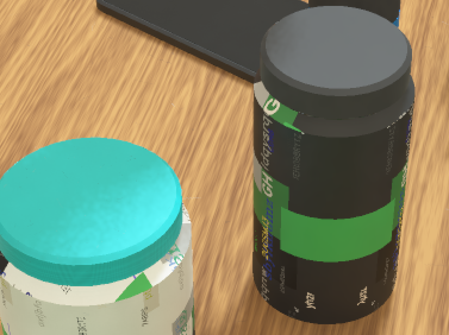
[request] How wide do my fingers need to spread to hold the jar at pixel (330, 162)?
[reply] About 6.2 centimeters
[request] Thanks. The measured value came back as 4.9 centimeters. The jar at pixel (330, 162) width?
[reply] 4.9 centimeters
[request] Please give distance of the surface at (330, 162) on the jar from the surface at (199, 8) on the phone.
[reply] About 20.8 centimeters
